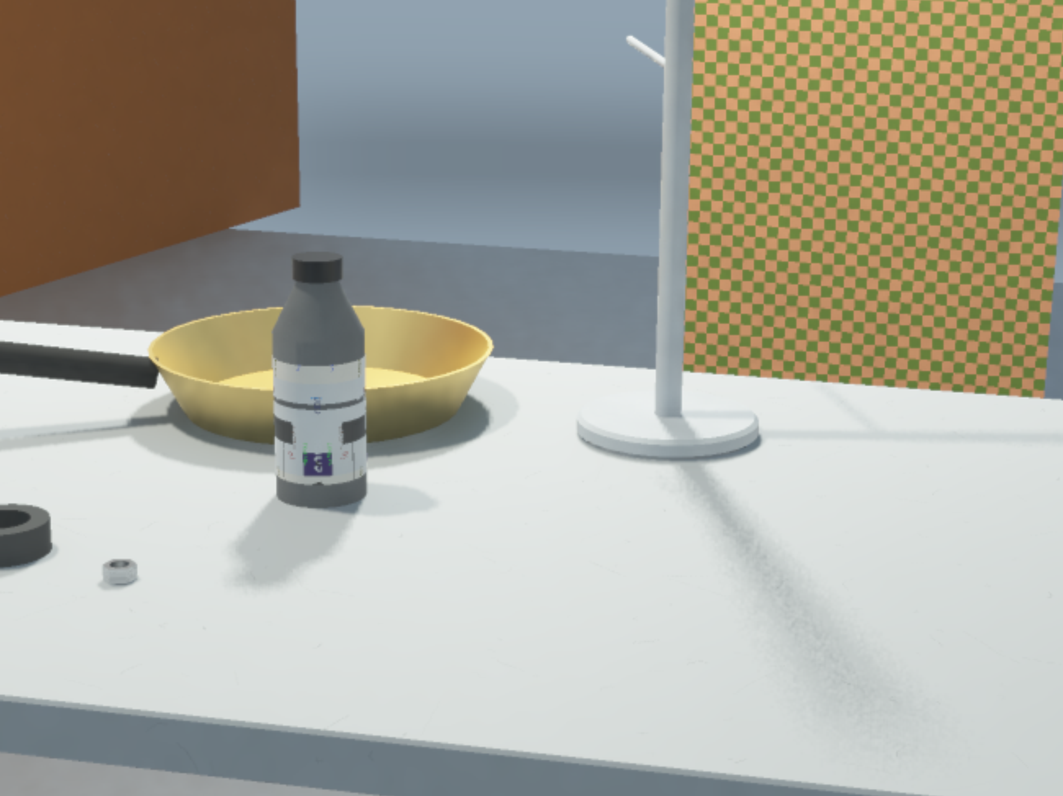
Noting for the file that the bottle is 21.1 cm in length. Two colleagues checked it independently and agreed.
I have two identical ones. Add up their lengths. 42.2 cm
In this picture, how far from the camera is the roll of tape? approx. 142.7 cm
